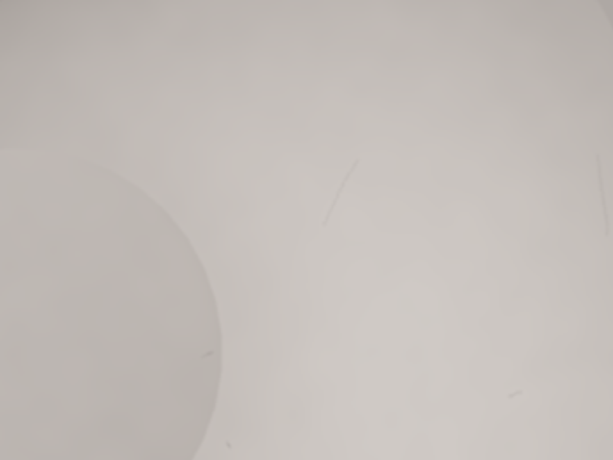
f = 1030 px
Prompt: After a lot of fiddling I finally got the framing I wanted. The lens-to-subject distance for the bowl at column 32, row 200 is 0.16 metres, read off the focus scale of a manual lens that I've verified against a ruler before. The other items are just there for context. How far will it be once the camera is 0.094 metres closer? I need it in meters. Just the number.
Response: 0.066

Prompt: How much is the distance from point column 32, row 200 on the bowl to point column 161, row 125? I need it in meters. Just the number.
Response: 0.024

